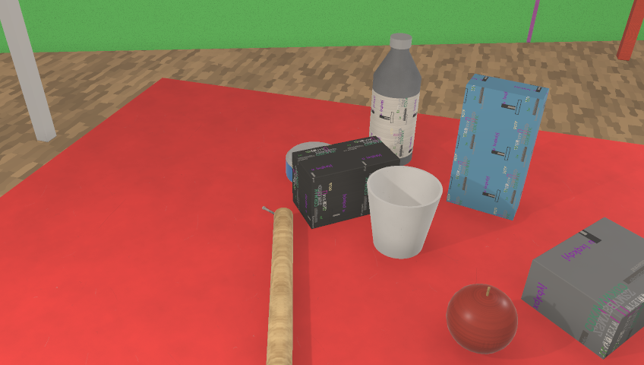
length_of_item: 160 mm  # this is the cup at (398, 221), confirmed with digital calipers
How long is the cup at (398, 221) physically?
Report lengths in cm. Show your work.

True size = 16.0 cm (as stated)
So the length is 16.0 cm.
